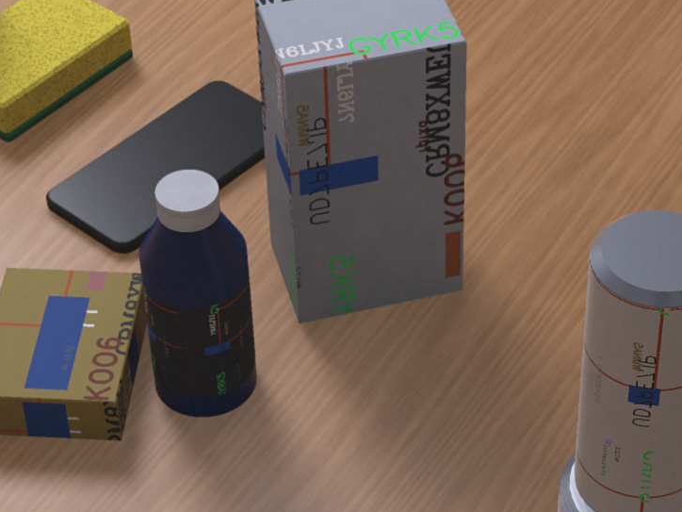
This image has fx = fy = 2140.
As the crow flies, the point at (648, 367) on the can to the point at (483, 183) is 40.4 cm.
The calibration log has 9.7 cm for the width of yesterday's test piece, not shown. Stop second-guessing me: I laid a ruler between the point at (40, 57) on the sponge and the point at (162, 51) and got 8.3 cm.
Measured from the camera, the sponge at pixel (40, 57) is 125.3 cm away.
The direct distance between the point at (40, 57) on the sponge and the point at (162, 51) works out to 8.3 cm.
